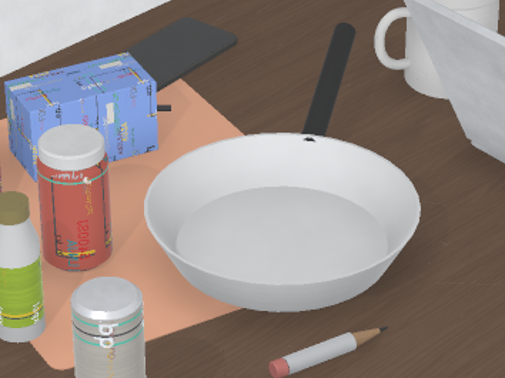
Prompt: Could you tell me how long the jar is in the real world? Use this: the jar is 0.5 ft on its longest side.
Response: 0.5 ft

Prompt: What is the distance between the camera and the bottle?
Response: 6.4 ft

